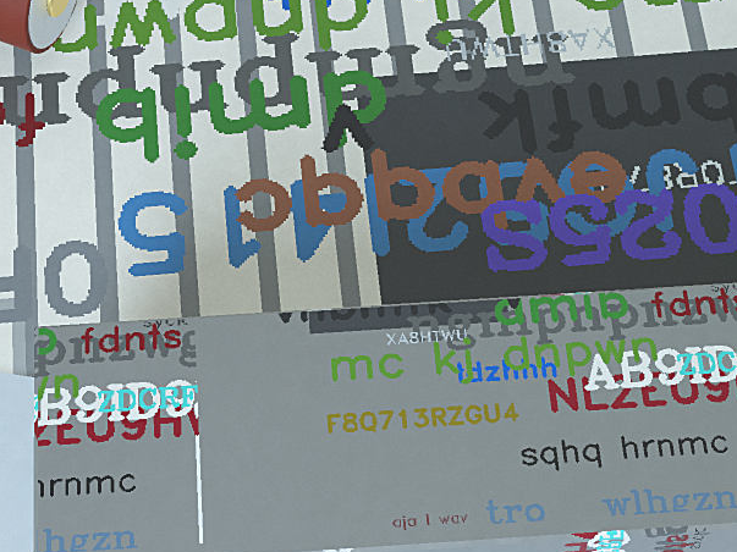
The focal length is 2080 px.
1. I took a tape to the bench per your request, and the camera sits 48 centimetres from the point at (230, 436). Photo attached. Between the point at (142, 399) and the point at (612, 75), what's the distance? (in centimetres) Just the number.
18.9
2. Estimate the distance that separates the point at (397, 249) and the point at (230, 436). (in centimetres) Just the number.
10.7
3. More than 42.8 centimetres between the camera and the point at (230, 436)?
Yes
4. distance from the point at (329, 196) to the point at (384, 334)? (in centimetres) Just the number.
9.2
